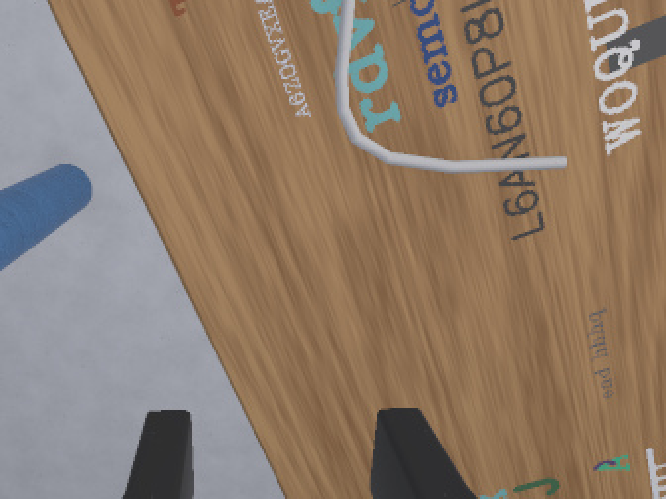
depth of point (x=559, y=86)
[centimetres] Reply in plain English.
24 centimeters or so.

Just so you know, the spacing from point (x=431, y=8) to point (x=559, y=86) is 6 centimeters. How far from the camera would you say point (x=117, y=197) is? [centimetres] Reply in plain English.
91 centimeters.

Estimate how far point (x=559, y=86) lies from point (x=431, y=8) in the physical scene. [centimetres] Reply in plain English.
That's given as 6 centimeters.

